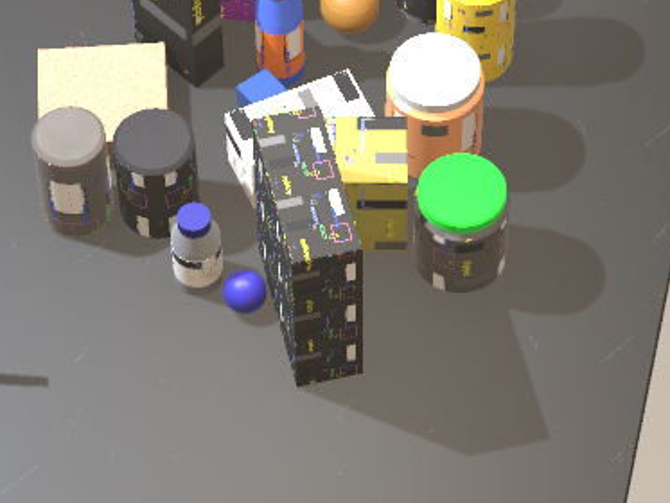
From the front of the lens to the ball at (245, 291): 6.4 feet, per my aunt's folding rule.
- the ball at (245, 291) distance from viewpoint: 6.4 feet
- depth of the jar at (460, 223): 6.3 feet
